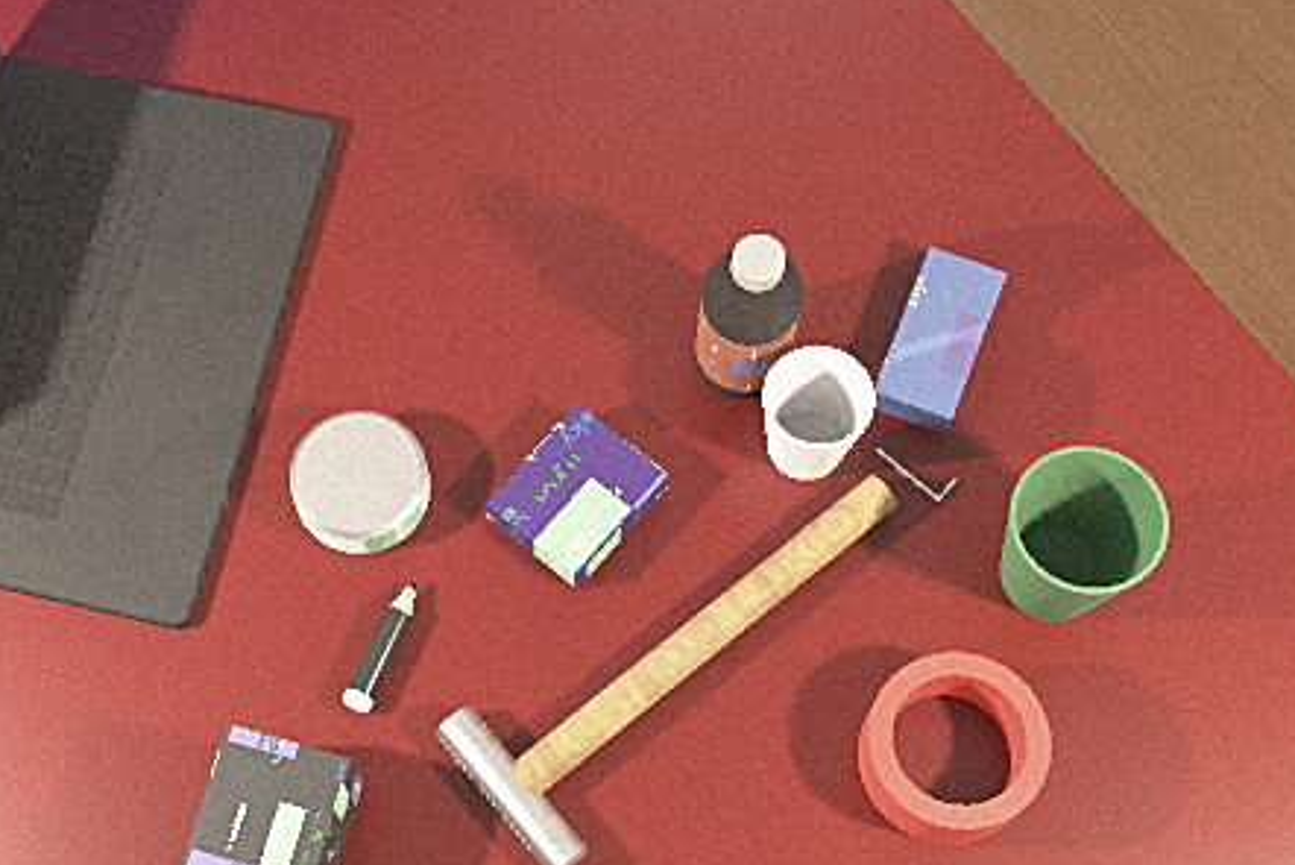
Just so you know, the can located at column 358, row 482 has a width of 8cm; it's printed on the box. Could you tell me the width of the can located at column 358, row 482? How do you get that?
True size ≈ 8.0 cm (your figure)
There's nothing to calculate: the width is 8.0 cm.
